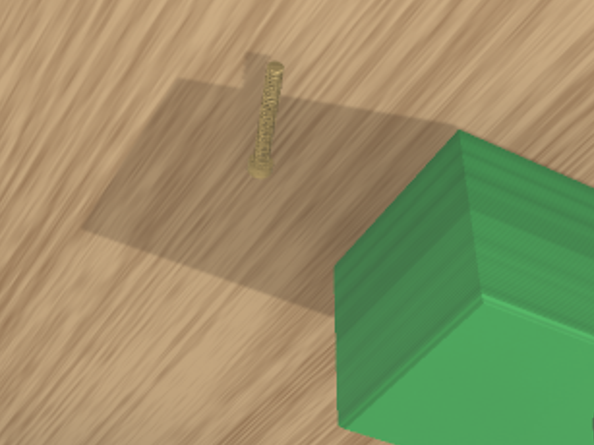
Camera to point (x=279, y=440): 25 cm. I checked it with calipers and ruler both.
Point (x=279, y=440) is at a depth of 25 cm.
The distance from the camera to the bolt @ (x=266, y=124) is 18 cm.
